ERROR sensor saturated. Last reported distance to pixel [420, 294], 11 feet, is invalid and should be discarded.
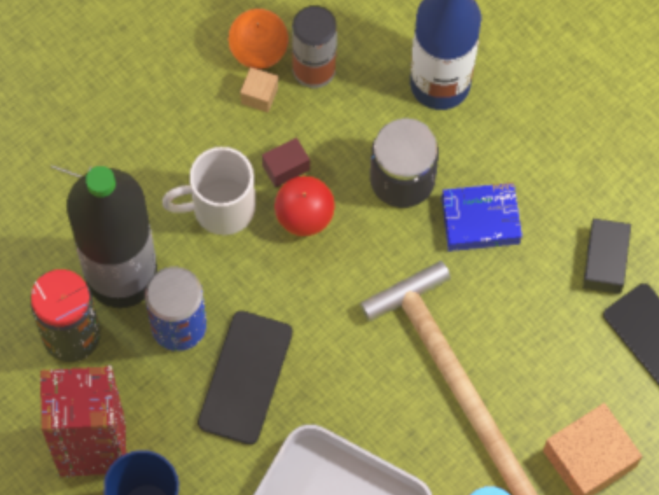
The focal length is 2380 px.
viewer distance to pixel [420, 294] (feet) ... 9.3
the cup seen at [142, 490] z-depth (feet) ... 9
